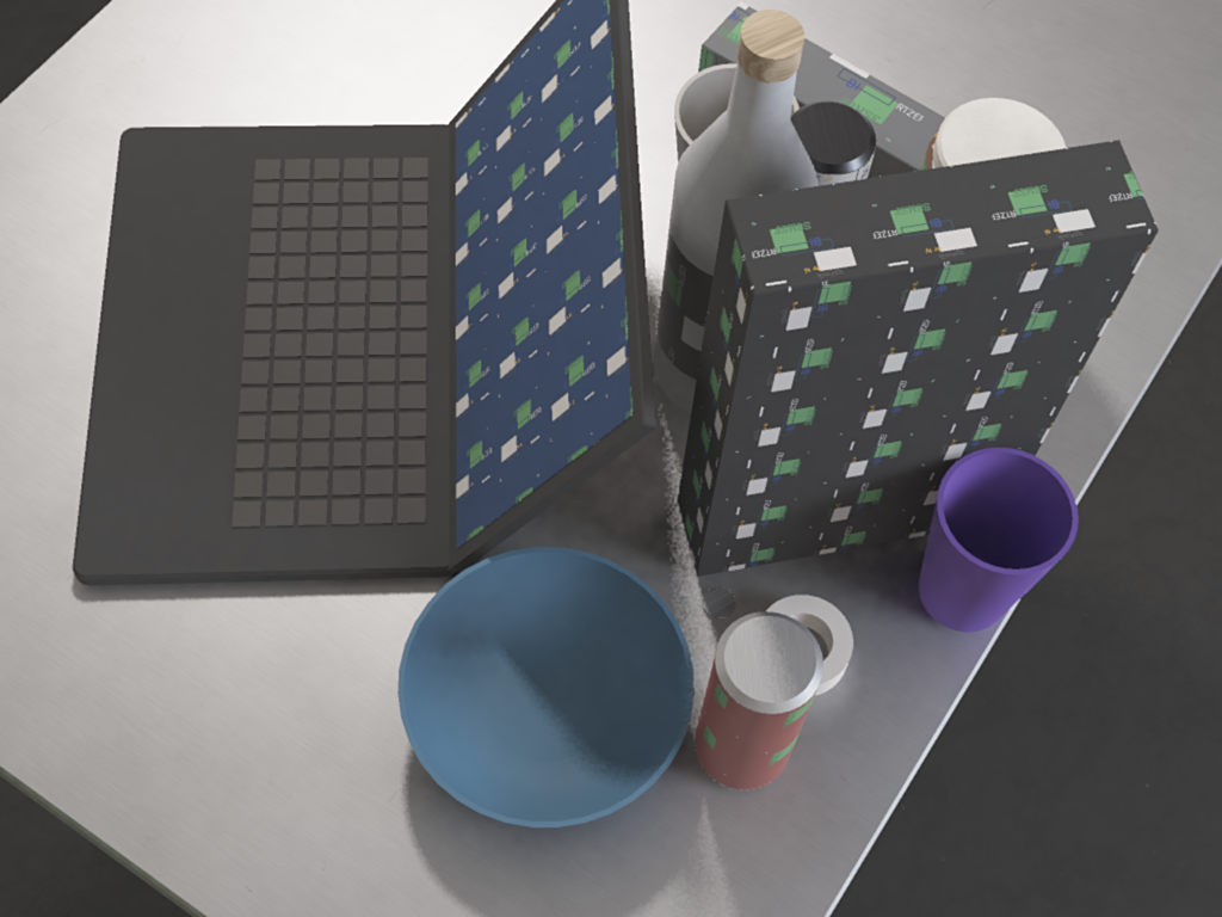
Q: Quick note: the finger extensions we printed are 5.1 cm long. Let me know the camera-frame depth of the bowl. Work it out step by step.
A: Physical size: about 15.9 cm
Opposite edges: (397, 687), (693, 687)
Size in pixels = 693 - 397 = 296 px
Focal length: about 1720 px
Distance = focal length * physical size / size in pixels = 1720 * 15.9 / 296 = 92.4 cm
